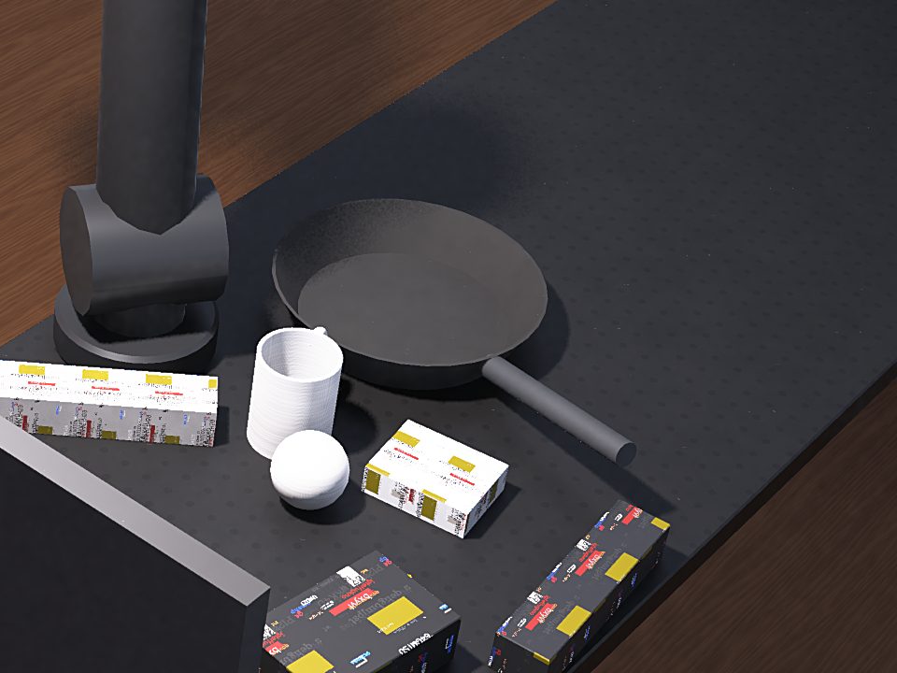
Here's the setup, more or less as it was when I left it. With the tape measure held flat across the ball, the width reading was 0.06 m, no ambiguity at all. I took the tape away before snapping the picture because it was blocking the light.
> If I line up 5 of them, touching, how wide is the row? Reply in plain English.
That would be 0.3 m.
